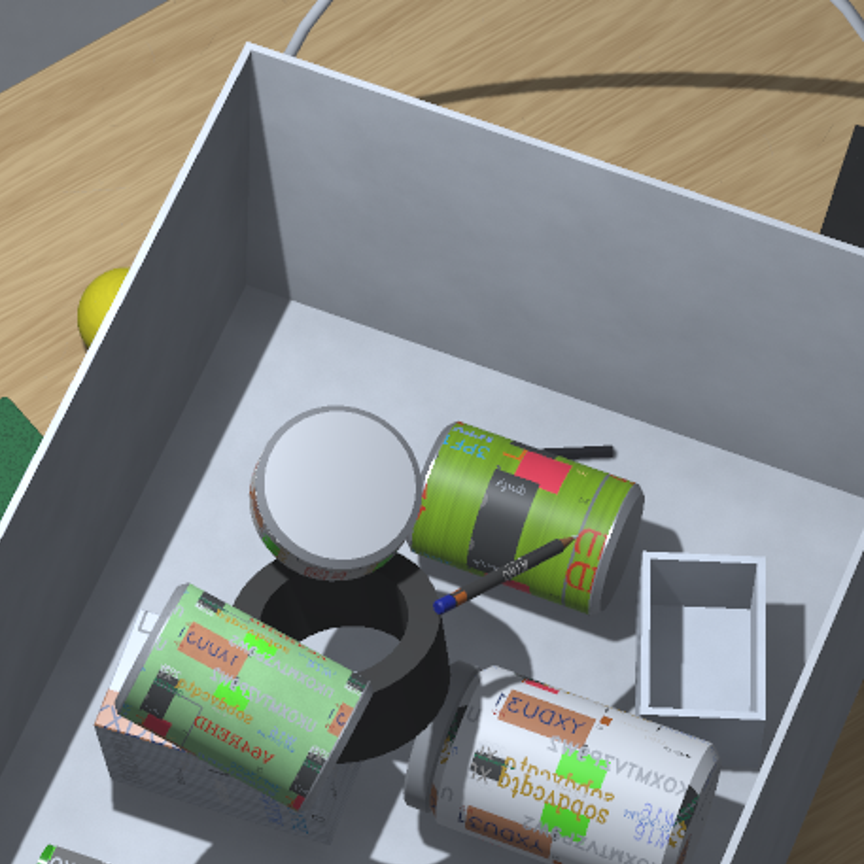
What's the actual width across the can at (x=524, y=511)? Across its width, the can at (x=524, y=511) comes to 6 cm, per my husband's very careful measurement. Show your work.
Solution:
Actual span = 6.0 cm (given)
No estimate is needed, so the answer is 6.0 cm.
